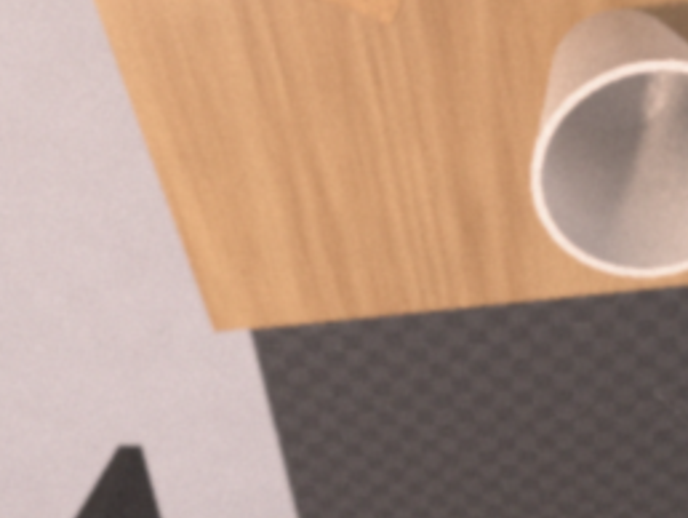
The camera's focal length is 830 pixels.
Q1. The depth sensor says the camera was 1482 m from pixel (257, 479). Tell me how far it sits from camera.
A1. I think there's been a mix-up: it looks like 1482 mm, not 1482 m.

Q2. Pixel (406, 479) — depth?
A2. I'd say 494 mm.

